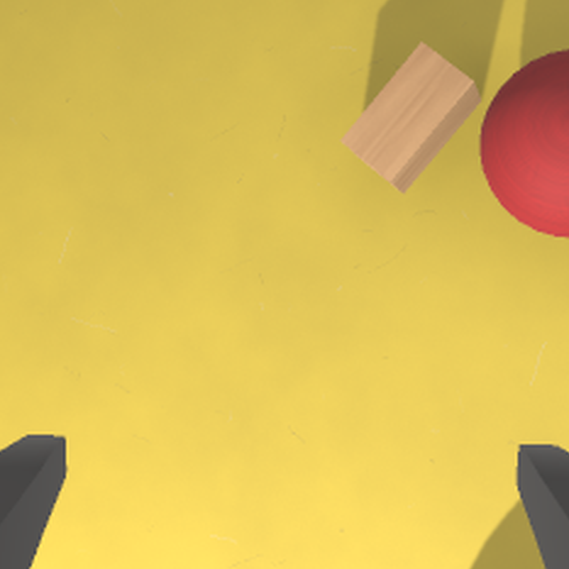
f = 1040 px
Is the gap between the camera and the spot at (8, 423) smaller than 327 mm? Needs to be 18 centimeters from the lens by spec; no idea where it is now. Nope
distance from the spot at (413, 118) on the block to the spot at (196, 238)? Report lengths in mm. Just about 109 mm.
